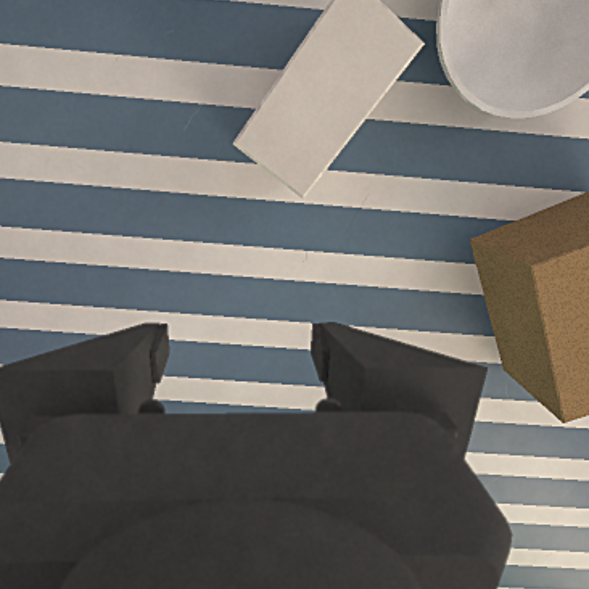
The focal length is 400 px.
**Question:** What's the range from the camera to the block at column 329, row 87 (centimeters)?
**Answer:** Approximately 17 centimetres.

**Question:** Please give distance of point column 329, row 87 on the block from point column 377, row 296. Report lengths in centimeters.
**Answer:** My estimate is 14 centimetres.

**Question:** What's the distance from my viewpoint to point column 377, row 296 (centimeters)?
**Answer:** Approximately 28 centimetres.

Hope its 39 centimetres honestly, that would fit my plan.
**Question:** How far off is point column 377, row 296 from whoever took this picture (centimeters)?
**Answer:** 28 centimetres or so.

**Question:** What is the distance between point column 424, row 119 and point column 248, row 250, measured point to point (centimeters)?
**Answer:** About 13 centimetres, straight-line.

